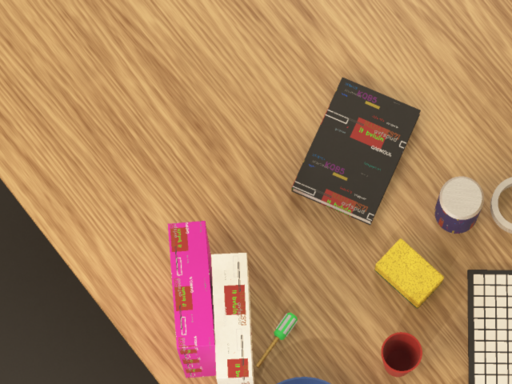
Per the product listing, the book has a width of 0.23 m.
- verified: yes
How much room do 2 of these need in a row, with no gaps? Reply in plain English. That would be 0.46 m.
